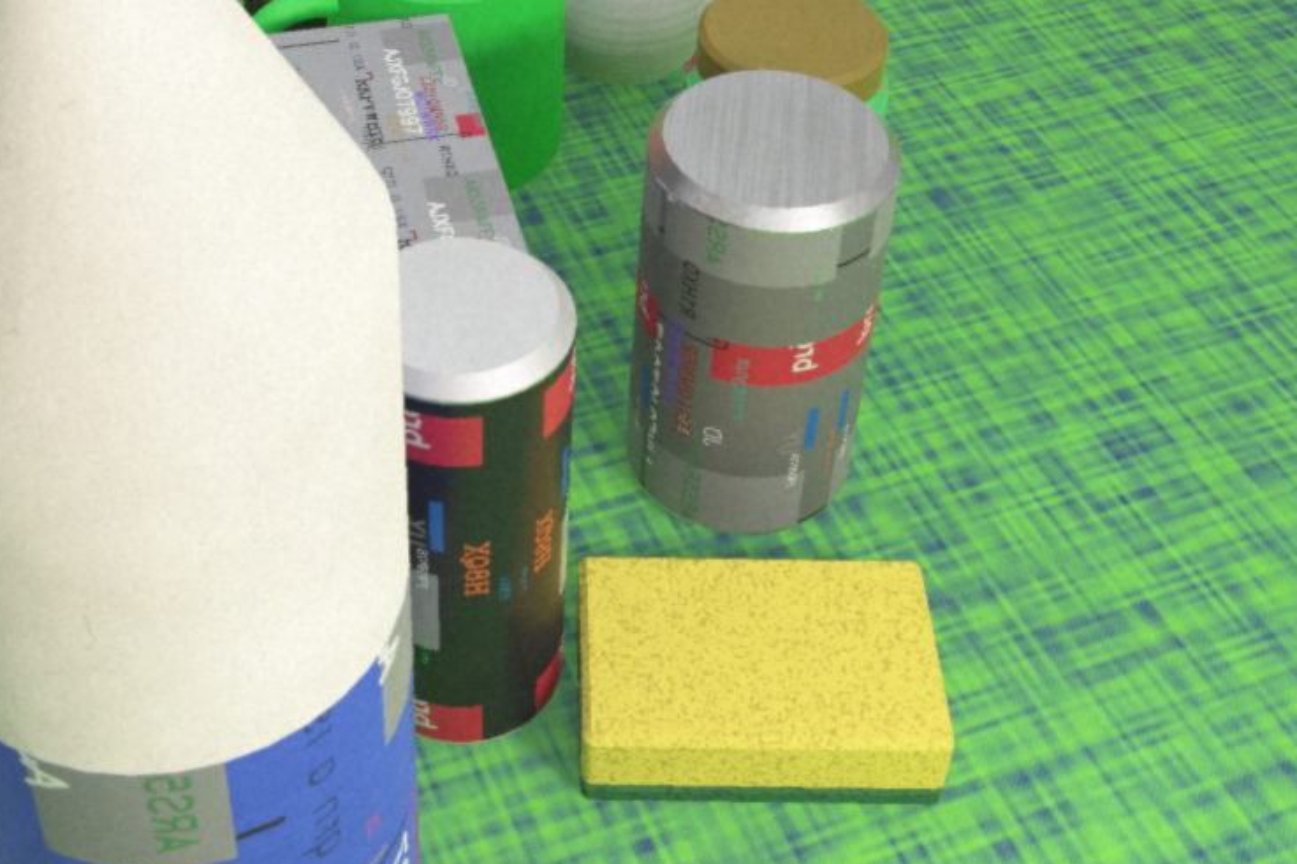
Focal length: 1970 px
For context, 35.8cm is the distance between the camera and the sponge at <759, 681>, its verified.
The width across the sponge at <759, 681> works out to 4.5cm.
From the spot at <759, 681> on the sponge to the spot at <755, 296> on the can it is 7cm.
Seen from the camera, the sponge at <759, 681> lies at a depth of 35.8cm.
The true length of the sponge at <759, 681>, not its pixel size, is 6.6cm.
